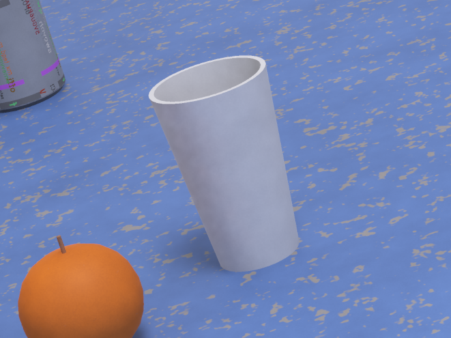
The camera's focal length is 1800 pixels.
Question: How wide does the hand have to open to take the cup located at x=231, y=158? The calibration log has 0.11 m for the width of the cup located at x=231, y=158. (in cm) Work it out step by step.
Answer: Actual span: about 11.0 cm, as given
No estimate is needed, so the answer is 11.0 cm.
